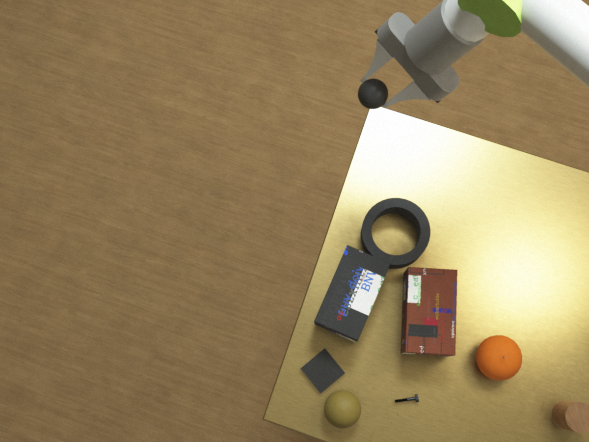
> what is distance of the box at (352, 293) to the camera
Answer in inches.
The range from the camera to the box at (352, 293) is 46.3 inches.
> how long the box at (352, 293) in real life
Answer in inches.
The span of the box at (352, 293) along its longest direction is 5.1 inches.
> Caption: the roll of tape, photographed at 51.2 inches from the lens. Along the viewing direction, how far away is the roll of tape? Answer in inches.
The camera sees the roll of tape at a depth of 51.2 inches.
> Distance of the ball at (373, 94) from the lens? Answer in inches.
The distance between the lens and the ball at (373, 94) is 41.8 inches.
